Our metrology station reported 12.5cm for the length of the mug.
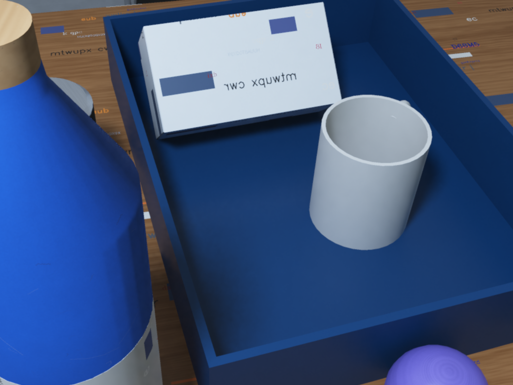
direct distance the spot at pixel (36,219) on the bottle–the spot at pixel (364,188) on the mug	31.6cm
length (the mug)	12.5cm
